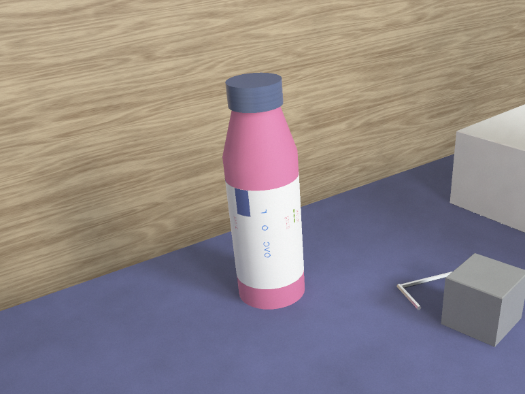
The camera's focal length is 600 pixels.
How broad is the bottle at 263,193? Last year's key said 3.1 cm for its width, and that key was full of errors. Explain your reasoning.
Distance: about 33.5 cm
Edge pixels: (226, 193), (299, 188)
Size in the image = sqrt((299 - 226)^2 + (193 - 188)^2) = 73 px
True size = distance * size in the image / focal length = 33.5 * 73 / 600 = 4.1 cm
